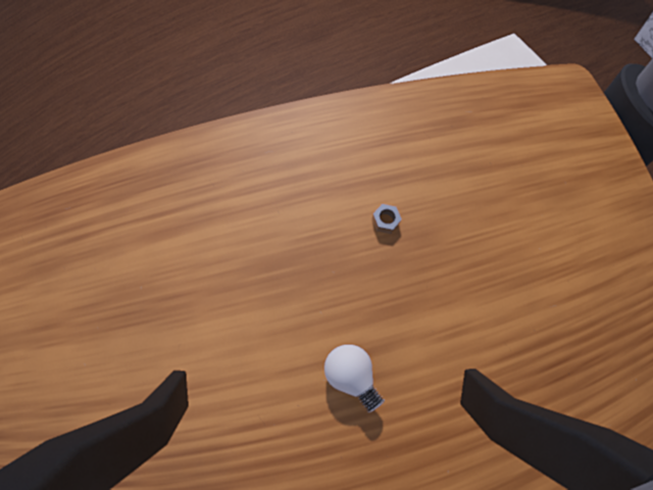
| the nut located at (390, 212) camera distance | 10.6 inches |
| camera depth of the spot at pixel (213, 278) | 10.1 inches |
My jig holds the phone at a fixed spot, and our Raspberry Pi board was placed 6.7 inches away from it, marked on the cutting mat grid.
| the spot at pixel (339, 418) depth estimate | 9 inches |
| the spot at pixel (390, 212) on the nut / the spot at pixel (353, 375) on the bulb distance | 4.3 inches |
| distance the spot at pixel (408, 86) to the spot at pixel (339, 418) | 9.8 inches |
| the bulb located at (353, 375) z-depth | 8.4 inches |
